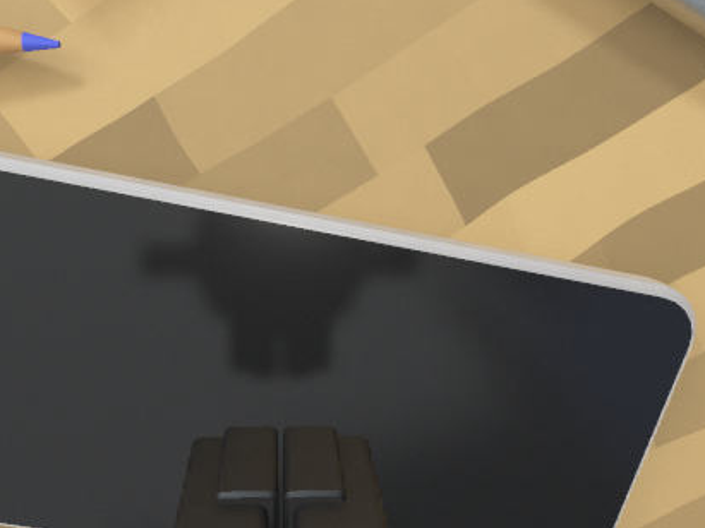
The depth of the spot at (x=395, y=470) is 0.133 m.
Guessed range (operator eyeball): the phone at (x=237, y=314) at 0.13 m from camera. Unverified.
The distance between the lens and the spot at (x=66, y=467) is 0.125 m.
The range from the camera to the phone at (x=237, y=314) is 0.119 m.
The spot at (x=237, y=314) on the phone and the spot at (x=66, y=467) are 0.048 m apart.
